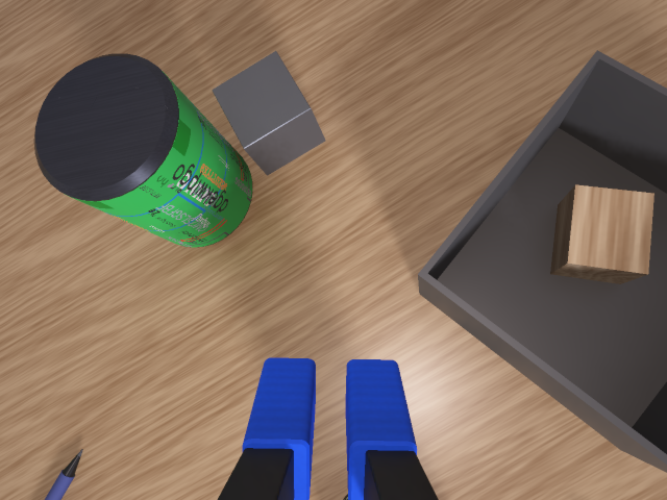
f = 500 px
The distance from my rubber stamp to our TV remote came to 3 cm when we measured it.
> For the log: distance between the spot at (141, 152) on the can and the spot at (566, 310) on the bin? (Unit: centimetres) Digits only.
23
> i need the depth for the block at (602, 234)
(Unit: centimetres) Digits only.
25
